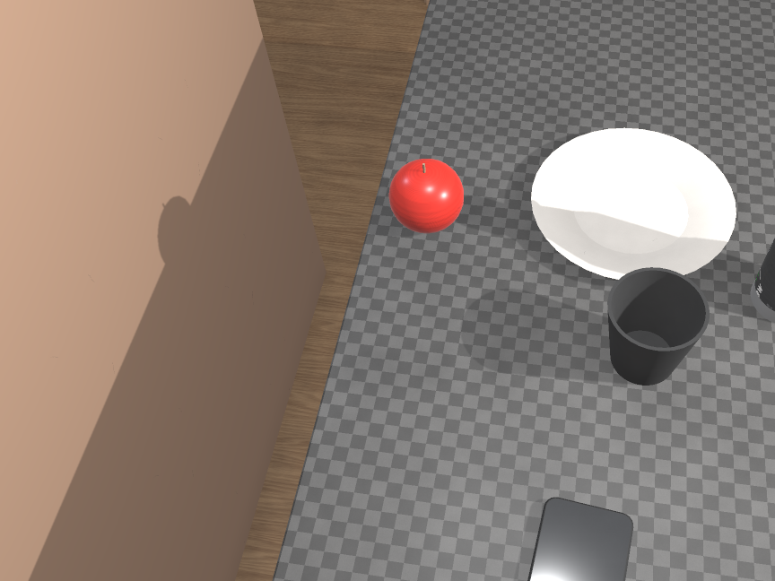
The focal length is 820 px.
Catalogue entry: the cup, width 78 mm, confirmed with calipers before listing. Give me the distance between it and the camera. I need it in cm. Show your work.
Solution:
Physical size = 7.8 cm, as given
Endpoints: (610, 291), (686, 353)
Size in the image = √((686 − 610)² + (353 − 291)²) = 98 px
Depth = focal length × physical size / size in the image = 820 × 7.8 / 98 = 65.3 cm
